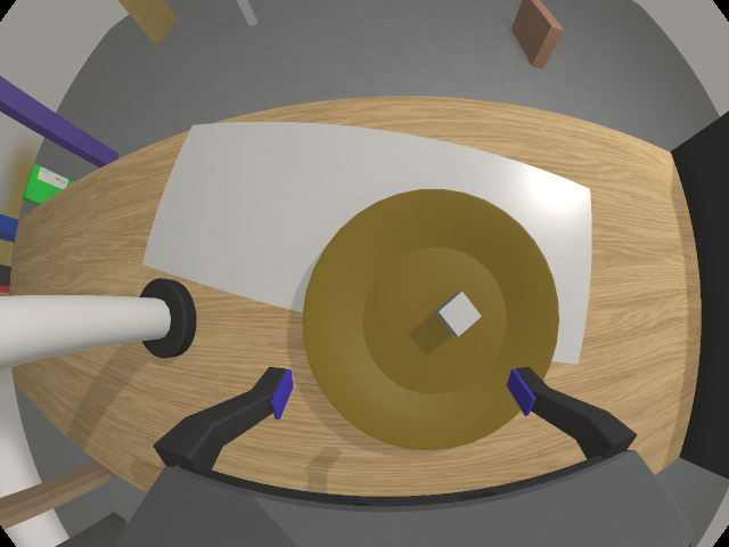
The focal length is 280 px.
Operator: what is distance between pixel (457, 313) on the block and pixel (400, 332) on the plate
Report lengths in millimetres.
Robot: 54 mm
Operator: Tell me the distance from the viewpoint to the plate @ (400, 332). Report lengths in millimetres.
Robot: 237 mm
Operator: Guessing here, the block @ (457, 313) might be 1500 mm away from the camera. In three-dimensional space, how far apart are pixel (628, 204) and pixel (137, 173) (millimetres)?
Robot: 692 mm
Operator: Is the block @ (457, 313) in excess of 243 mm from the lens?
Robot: no
